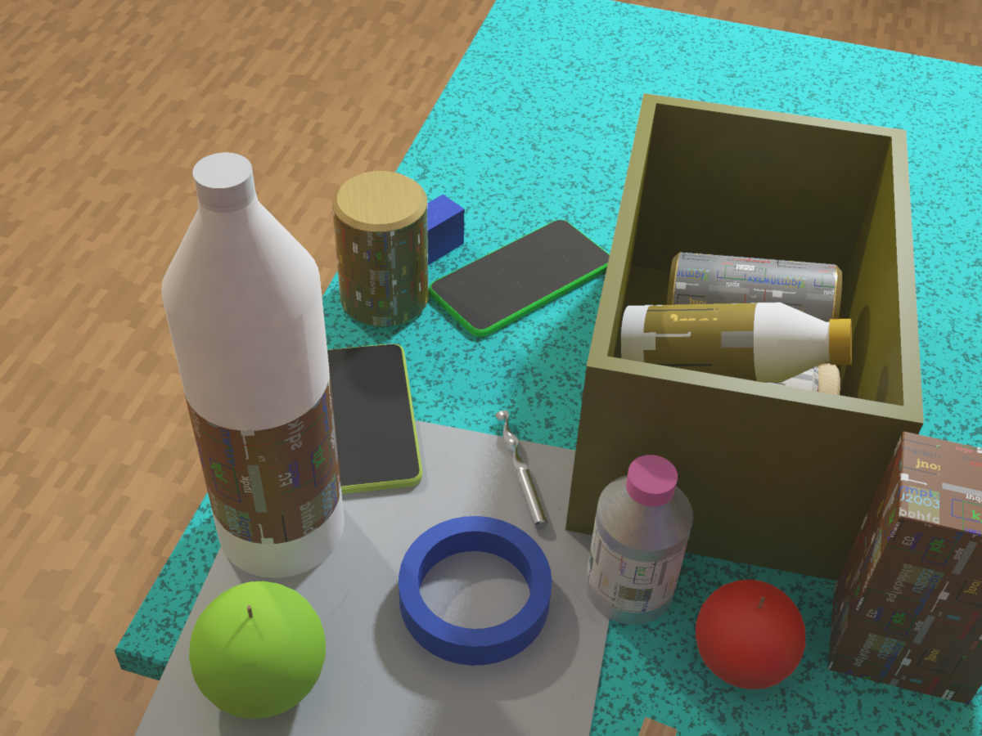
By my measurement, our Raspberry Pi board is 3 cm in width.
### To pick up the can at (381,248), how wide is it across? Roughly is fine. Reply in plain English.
Around 7 cm, I'd say.

